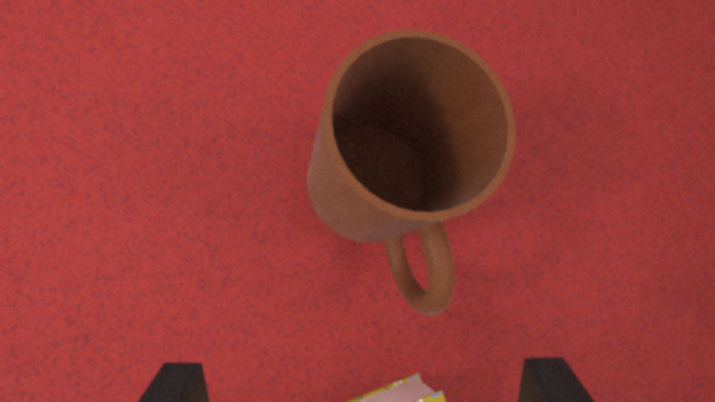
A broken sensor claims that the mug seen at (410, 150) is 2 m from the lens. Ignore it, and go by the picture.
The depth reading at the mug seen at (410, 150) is 0.25 m.
